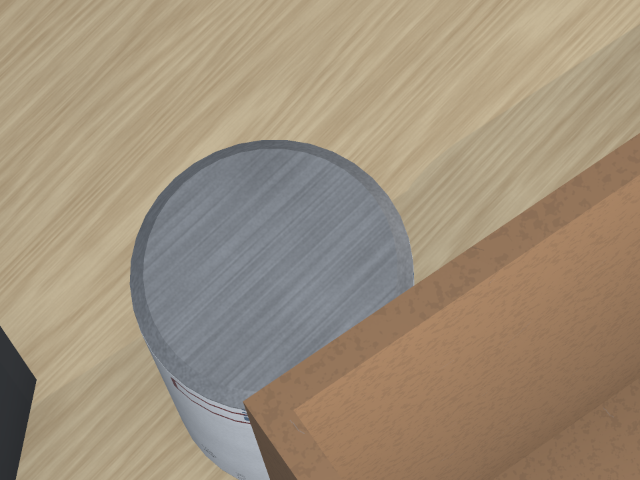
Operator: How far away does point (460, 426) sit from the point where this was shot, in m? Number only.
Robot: 0.59
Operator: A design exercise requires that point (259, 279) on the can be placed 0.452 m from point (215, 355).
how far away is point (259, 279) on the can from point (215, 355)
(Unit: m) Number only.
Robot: 0.023
